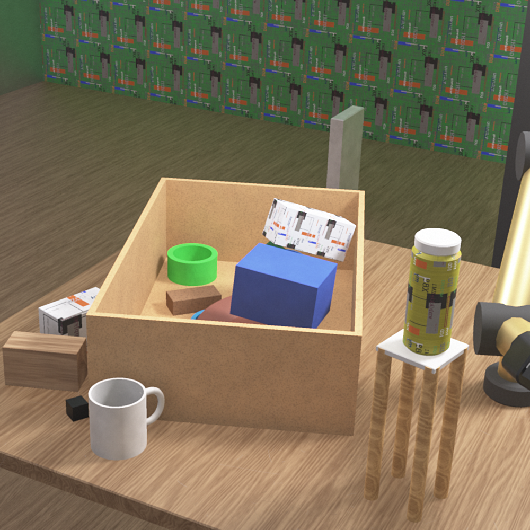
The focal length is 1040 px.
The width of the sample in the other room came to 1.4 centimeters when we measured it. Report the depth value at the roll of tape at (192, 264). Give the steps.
Real size ≈ 9.5 cm
Edges: (167, 264), (217, 264)
Apparent size = 217 - 167 = 50 px
Distance = focal length * real size / apparent size = 1040 * 9.5 / 50 = 197.6 cm
